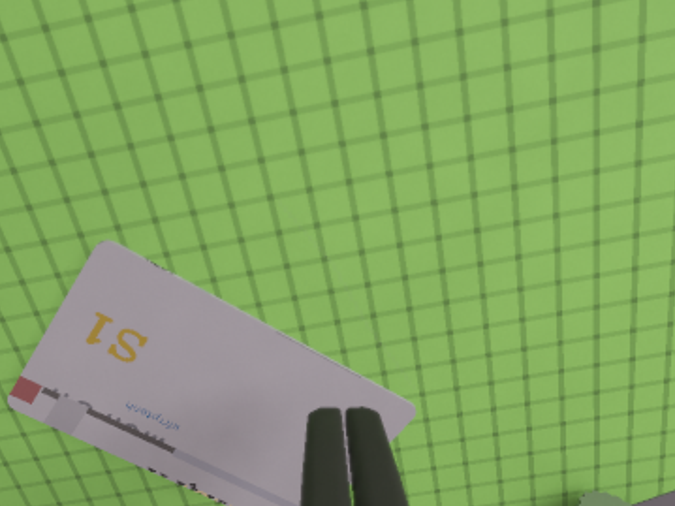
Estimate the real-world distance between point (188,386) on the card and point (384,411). roughly 48mm
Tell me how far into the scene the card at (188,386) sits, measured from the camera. roughly 153mm
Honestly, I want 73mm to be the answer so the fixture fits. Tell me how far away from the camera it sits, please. roughly 153mm
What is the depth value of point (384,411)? roughly 160mm
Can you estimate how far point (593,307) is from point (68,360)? roughly 121mm
